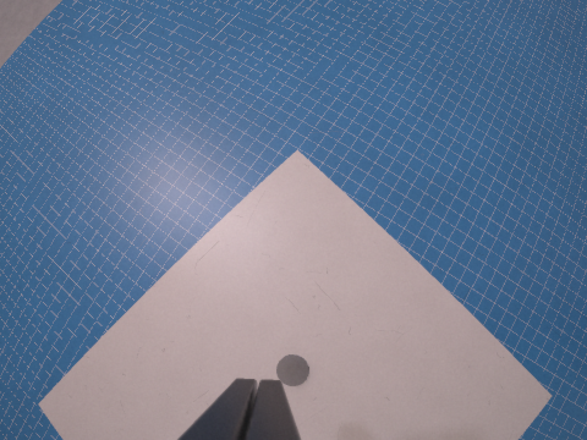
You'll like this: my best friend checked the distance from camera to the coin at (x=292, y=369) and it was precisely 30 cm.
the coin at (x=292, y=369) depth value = 30 cm
